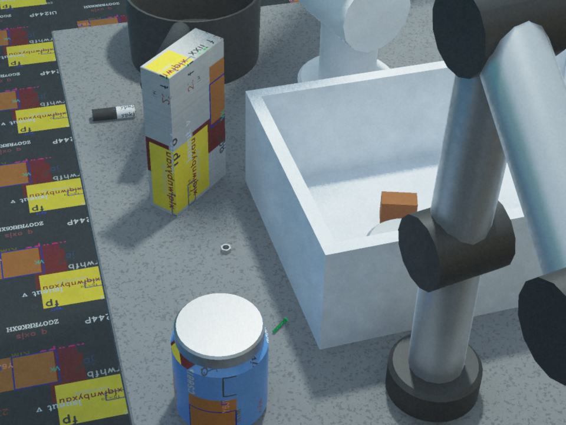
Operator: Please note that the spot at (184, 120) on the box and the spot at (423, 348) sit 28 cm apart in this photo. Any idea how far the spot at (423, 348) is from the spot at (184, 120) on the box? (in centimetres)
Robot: 28 cm
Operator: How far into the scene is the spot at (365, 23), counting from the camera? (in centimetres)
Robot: about 96.5 cm
